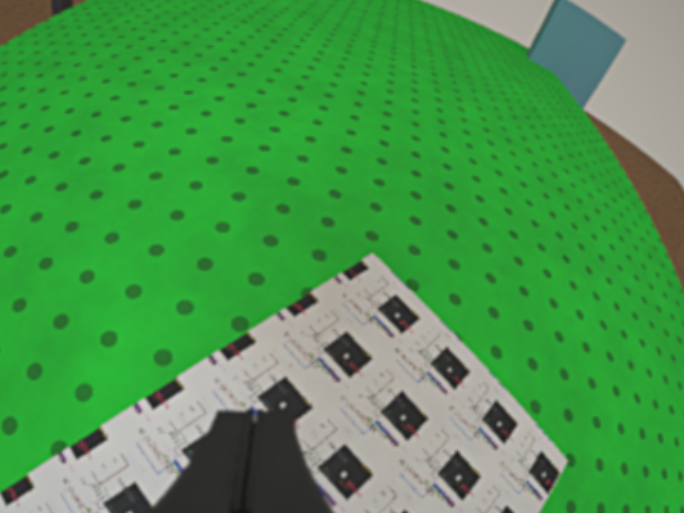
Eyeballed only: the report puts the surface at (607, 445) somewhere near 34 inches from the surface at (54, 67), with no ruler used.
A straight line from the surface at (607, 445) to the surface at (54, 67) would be 28 inches long.
